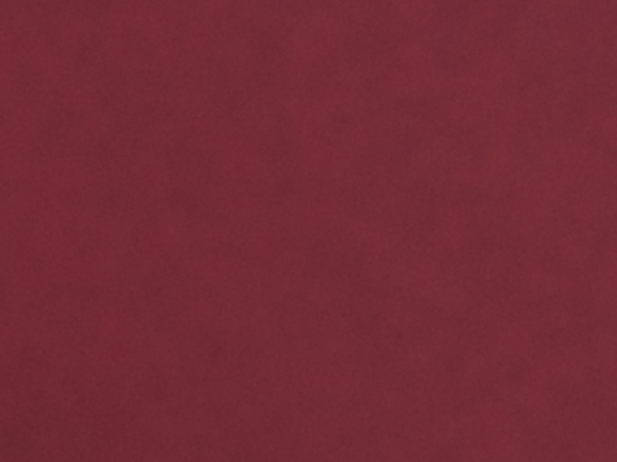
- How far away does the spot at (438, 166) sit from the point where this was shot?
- 12.8 inches.
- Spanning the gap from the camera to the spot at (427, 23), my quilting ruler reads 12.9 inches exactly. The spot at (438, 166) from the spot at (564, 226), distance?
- 0.5 inches.
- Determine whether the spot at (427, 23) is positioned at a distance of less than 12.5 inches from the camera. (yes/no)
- No.
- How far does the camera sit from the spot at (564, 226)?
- 13.3 inches.
